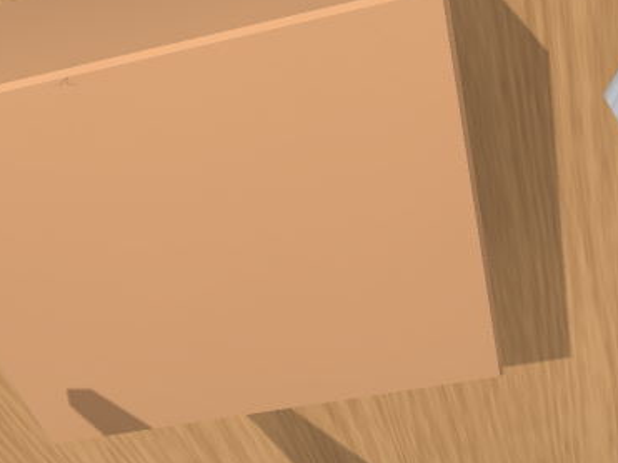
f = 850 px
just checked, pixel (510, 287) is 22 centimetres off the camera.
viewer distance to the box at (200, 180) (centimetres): 15
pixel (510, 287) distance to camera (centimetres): 22
